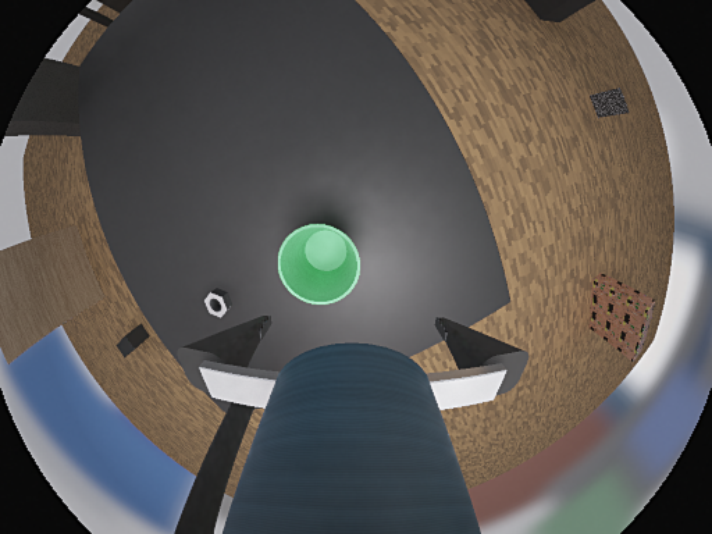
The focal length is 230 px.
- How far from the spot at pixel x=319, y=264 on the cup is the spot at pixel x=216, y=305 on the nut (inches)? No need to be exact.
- Just about 8 inches.
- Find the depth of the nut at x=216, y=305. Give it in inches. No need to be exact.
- 13 inches.
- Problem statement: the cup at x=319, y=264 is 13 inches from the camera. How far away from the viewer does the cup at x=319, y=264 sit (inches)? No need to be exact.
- According to the information above, 13 inches.
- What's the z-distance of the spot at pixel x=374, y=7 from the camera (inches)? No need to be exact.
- It's 28 inches away.
